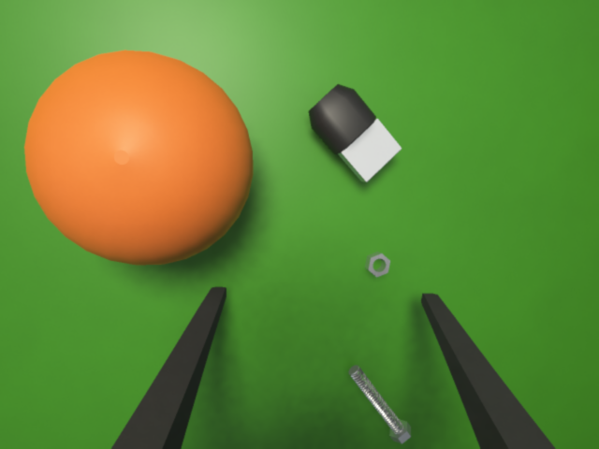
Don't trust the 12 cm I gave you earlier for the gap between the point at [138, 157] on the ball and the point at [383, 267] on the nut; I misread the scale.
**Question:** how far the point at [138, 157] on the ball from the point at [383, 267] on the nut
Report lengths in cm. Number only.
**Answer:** 11.9

